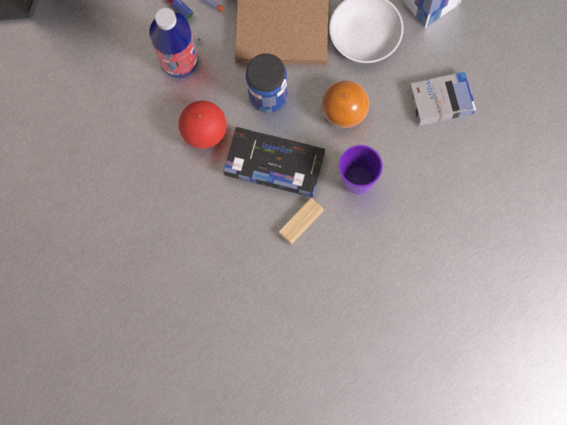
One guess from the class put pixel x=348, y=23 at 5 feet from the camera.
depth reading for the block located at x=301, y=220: 5.7 feet
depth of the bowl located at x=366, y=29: 6 feet
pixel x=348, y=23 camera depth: 6 feet
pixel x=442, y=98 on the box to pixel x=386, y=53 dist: 0.4 feet
